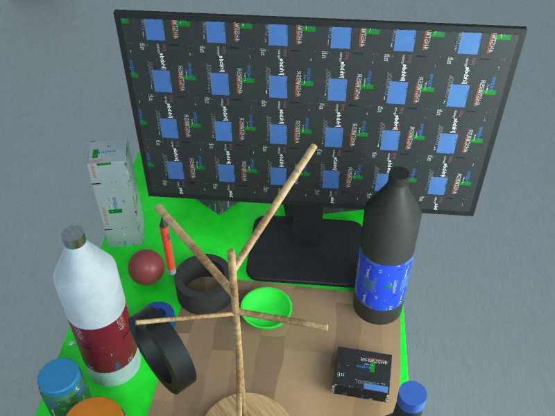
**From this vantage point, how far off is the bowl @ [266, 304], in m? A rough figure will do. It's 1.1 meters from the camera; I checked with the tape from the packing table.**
1.1 meters

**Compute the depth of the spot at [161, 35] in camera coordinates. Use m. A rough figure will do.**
0.91 meters

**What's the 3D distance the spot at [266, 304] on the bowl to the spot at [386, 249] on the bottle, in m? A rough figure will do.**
0.26 meters

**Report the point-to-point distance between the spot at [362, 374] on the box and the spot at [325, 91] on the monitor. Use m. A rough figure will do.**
0.43 meters

